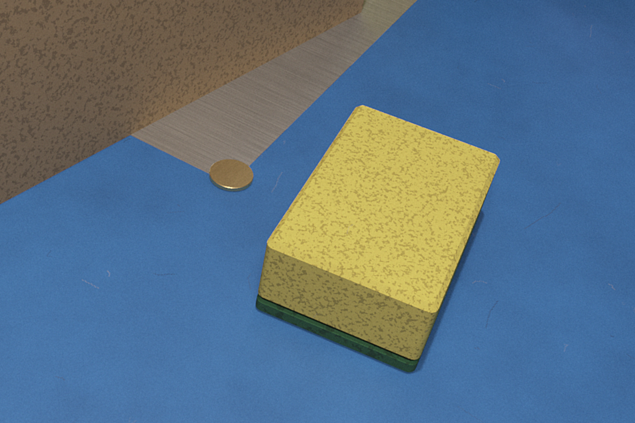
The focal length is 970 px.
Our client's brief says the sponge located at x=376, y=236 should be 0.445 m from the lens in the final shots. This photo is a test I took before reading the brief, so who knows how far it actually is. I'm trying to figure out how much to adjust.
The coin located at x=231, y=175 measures 0.018 m across.
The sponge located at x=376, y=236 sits 0.333 m from the camera.
